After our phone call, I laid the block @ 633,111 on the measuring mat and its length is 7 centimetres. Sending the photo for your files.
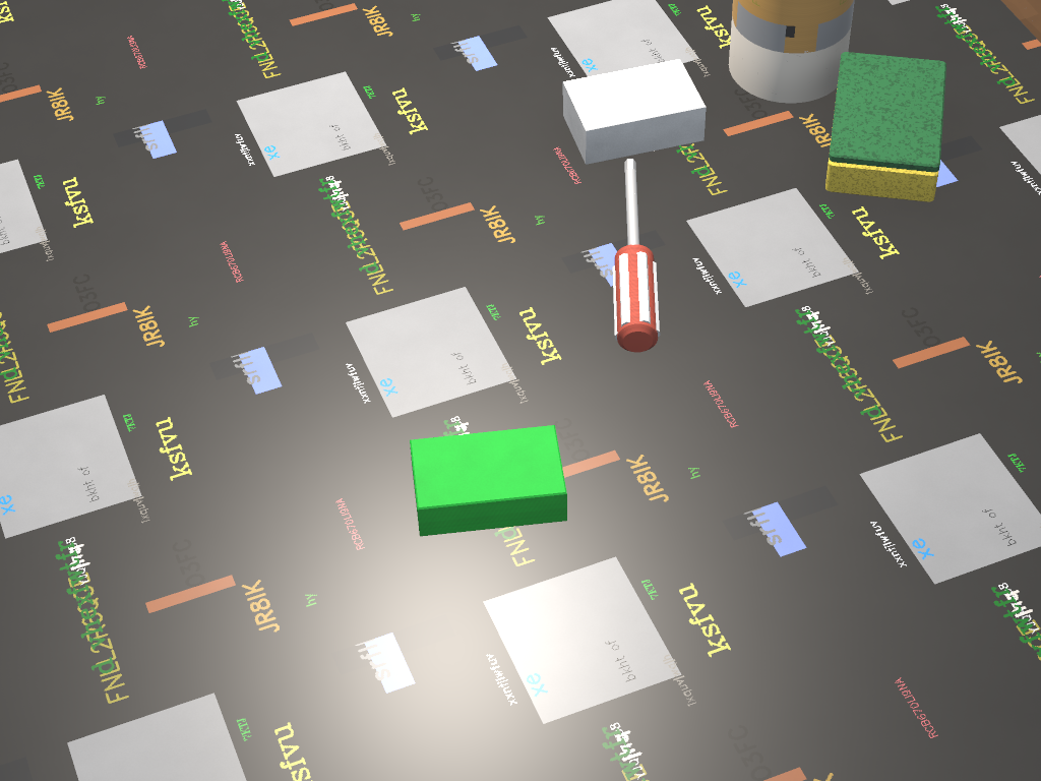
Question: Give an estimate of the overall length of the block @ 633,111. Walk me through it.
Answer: True size ~ 7.0 cm (as stated)
Answer: 7.0 cm
